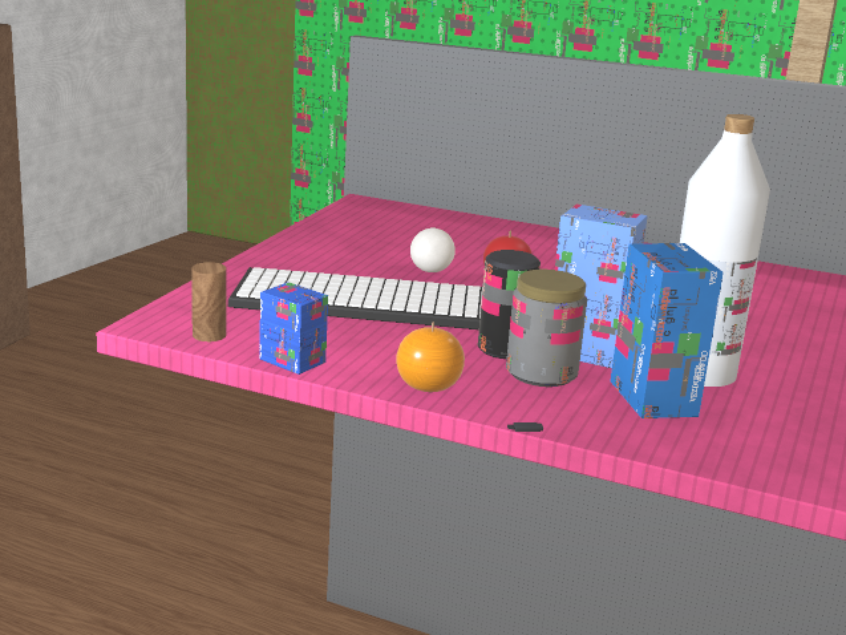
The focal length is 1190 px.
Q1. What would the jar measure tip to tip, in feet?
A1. 0.4

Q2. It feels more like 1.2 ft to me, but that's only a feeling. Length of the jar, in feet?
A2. 0.4

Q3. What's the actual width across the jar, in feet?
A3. 0.3

